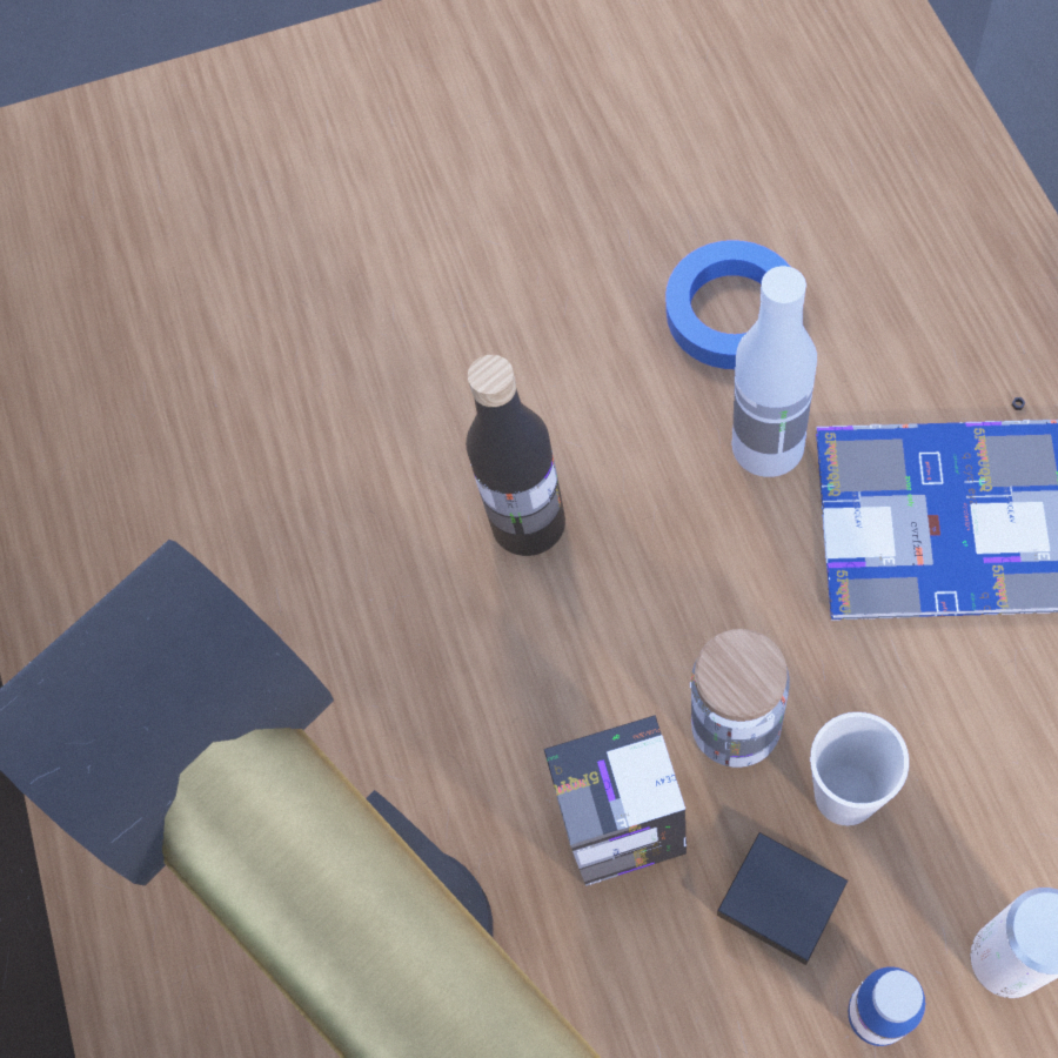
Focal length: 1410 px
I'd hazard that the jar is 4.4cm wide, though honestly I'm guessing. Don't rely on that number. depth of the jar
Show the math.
Real size ≈ 6.5 cm
Edge pixels: (691, 698), (787, 698)
Size in the image = 787 − 691 = 96 px
Distance = focal length × real size ÷ size in the image = 1410 × 6.5 ÷ 96 = 95.5 cm
